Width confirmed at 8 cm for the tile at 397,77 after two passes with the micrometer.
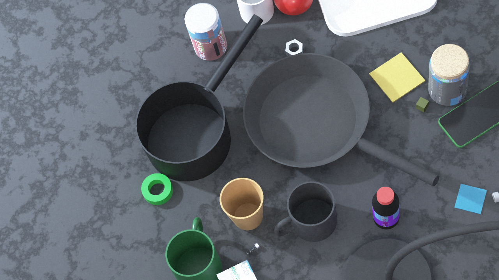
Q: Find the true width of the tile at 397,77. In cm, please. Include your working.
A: Physical span = 8.0 cm, as given
Answer: 8.0 cm
